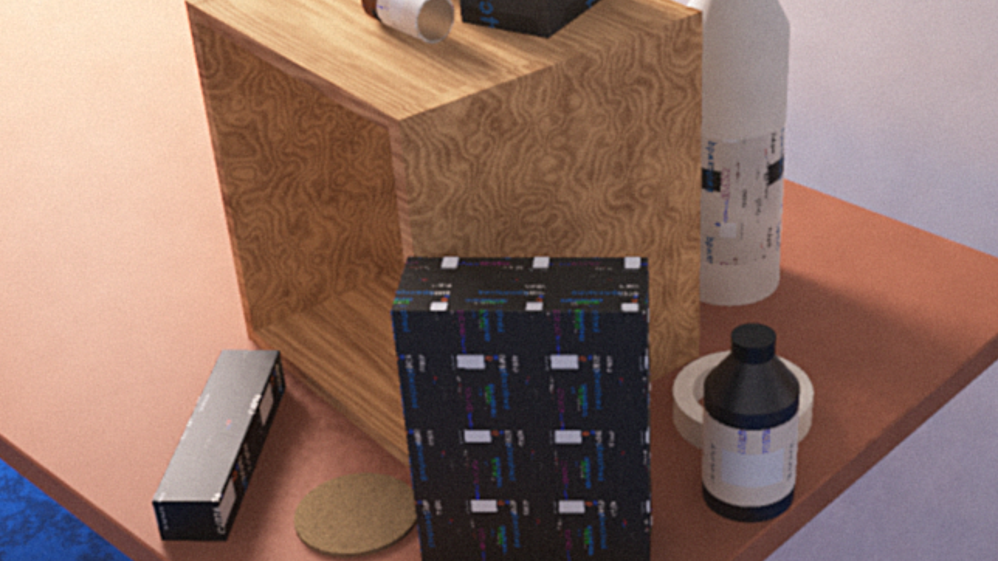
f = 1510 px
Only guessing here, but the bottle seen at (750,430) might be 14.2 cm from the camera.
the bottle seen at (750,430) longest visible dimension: 14.1 cm
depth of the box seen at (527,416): 92.2 cm
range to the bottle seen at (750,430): 100 cm
